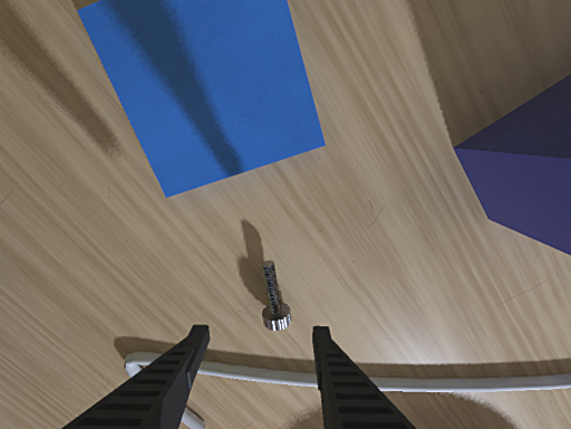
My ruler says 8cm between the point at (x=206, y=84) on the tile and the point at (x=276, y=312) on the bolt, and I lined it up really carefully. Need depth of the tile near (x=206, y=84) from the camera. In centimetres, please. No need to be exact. 8cm
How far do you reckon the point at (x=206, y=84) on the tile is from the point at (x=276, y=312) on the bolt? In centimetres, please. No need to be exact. 8cm
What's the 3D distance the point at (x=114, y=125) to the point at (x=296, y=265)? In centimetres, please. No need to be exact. 8cm
